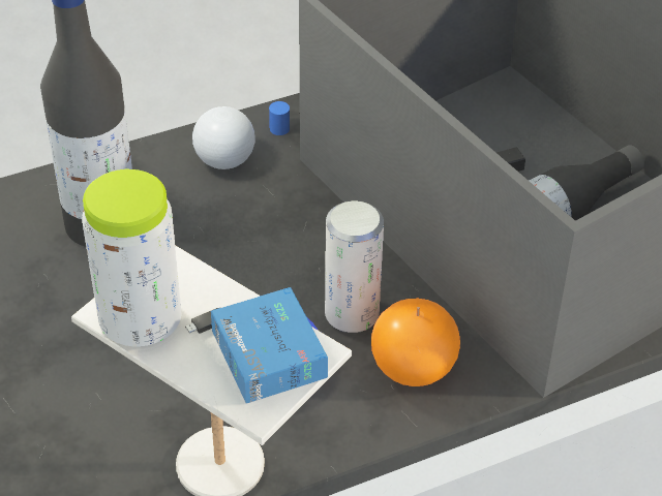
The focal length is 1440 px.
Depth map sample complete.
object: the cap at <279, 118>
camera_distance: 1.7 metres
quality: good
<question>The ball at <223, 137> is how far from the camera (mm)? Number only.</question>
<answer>1626</answer>
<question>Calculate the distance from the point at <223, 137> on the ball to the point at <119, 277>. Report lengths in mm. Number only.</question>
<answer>488</answer>
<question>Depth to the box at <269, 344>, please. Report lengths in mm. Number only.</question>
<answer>1199</answer>
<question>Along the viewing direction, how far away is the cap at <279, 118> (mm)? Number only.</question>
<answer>1700</answer>
